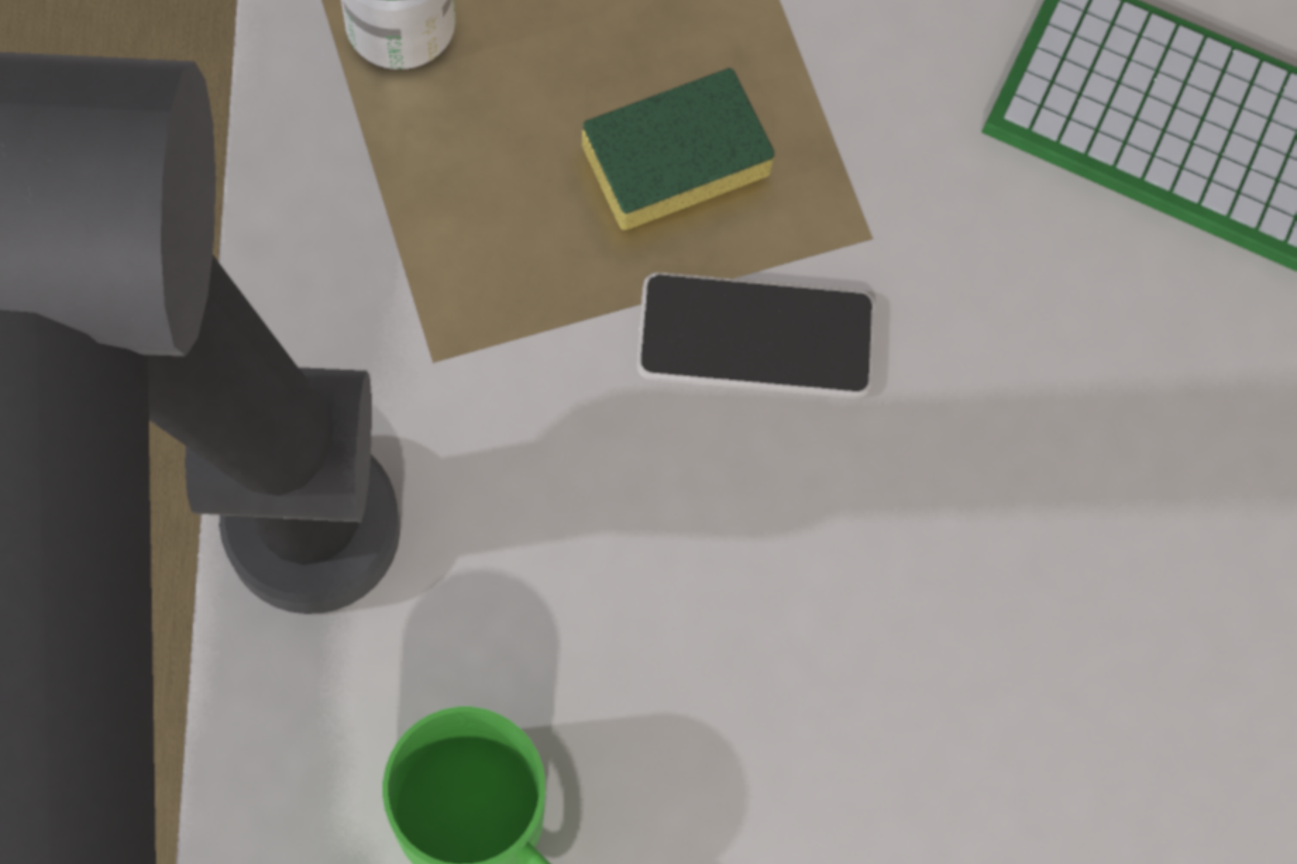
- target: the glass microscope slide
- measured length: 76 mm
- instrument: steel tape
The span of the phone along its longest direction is 141 mm.
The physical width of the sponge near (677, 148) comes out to 72 mm.
